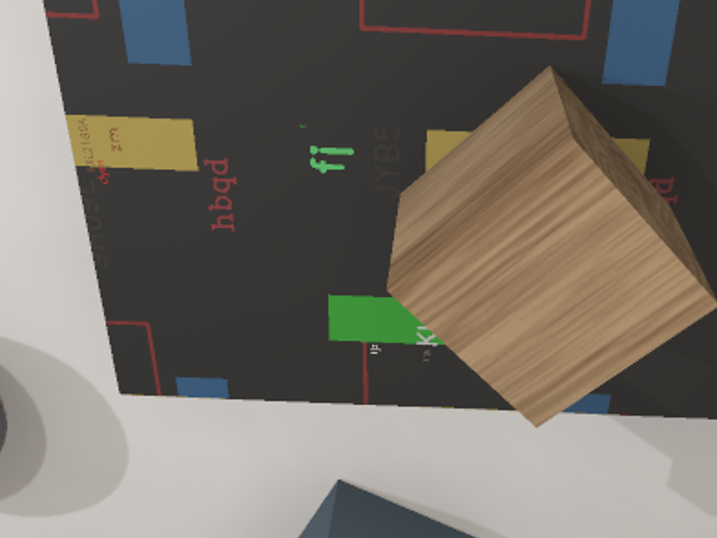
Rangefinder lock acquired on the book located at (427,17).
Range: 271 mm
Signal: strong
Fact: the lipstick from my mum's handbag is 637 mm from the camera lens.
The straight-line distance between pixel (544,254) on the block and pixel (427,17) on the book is 89 mm.
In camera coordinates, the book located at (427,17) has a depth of 271 mm.
